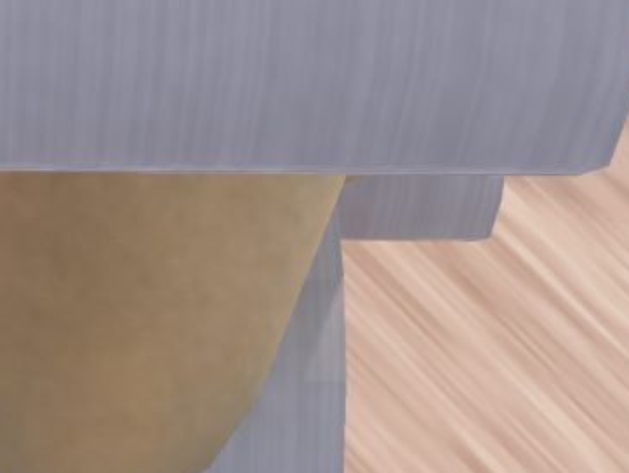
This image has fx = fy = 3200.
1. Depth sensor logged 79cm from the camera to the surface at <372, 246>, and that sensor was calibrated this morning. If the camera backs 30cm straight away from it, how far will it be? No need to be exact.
109cm.
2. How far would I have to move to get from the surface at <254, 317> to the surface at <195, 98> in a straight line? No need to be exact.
12cm.
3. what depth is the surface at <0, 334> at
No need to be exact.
39cm.
